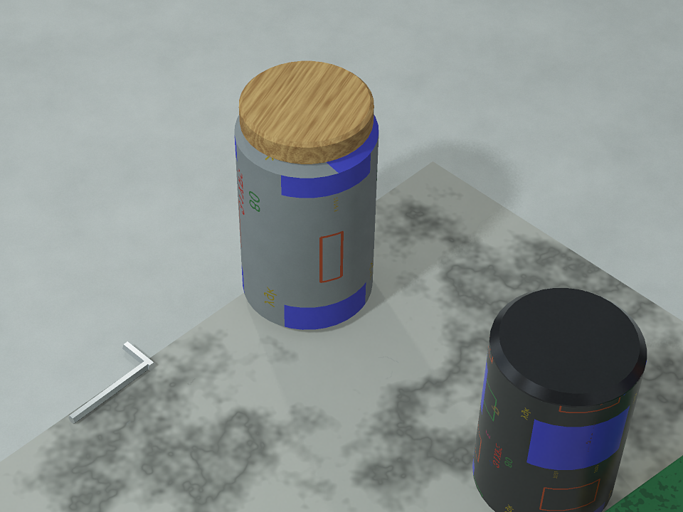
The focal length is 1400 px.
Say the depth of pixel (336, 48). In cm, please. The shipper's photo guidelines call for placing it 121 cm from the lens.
Close to 99 cm.
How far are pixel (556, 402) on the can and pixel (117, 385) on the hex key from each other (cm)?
Somewhere around 26 cm.
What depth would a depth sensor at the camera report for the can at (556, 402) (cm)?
It's about 63 cm away.
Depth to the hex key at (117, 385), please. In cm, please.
Somewhere near 77 cm.
